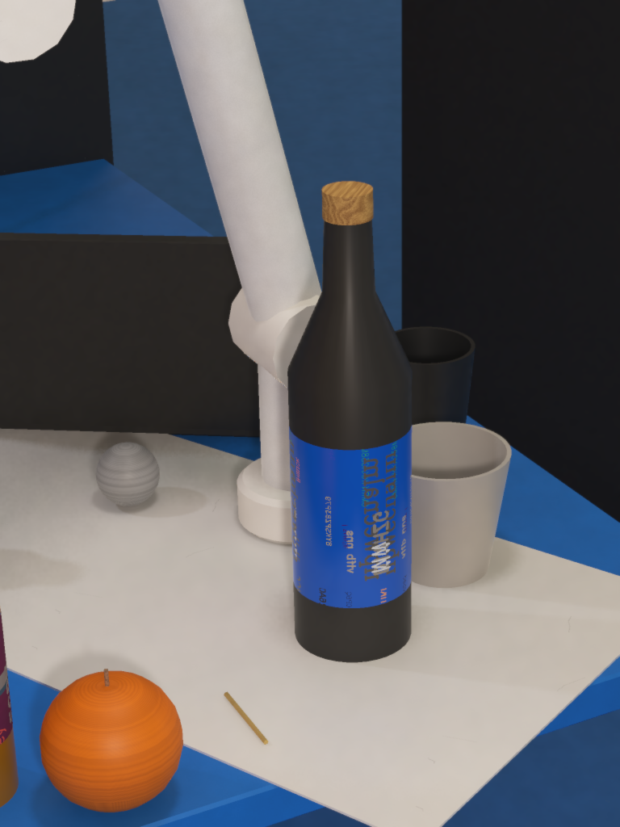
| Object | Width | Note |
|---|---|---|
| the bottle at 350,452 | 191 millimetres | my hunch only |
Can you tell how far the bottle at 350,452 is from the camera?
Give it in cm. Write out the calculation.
True size ≈ 7.4 cm
Edge pixels: (289, 421), (411, 421)
Apparent size = 411 - 289 = 122 px
Focal length ≈ 1850 px
Depth = focal length × true size / apparent size = 1850 × 7.4 / 122 = 112.2 cm
